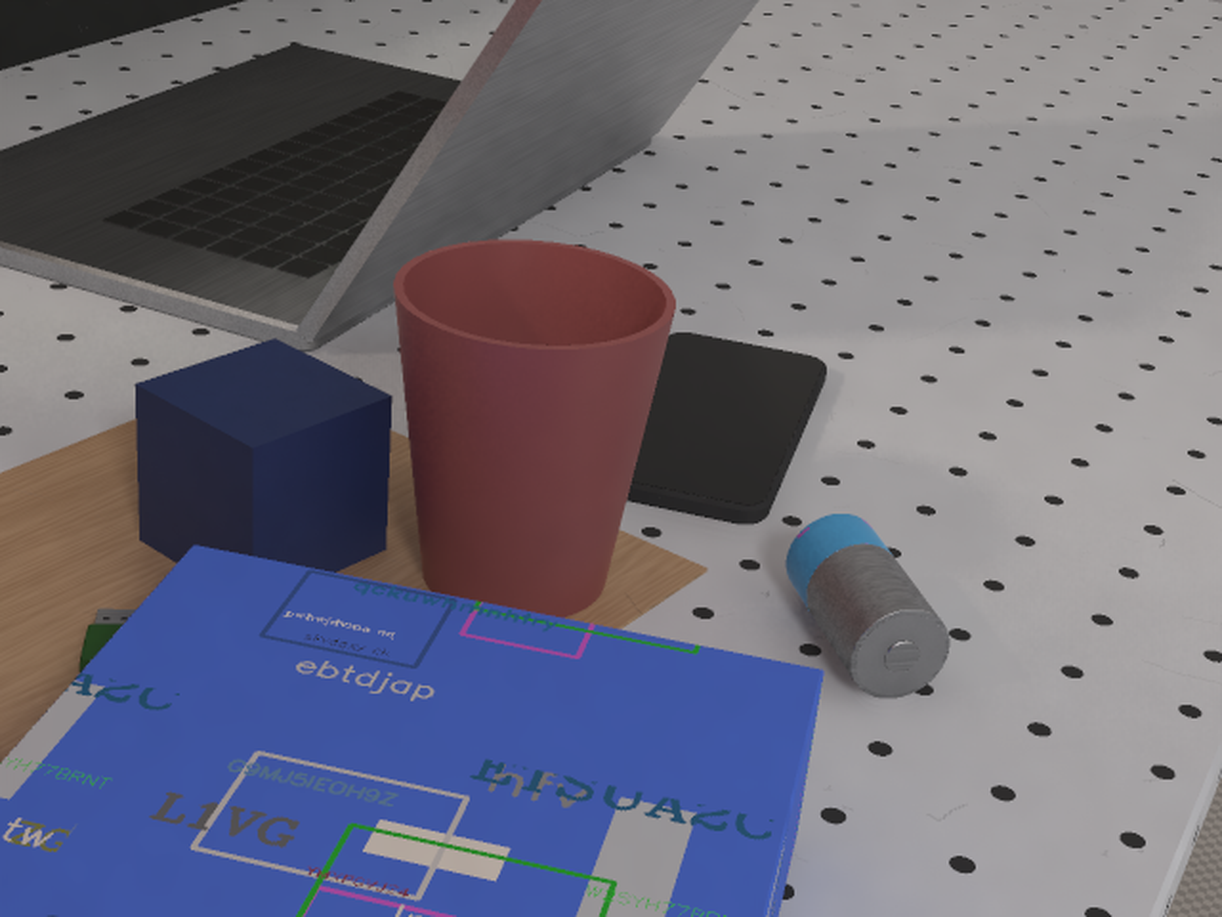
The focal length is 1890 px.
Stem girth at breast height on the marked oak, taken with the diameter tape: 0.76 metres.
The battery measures 0.032 metres across.
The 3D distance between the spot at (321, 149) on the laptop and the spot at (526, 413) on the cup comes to 0.451 metres.
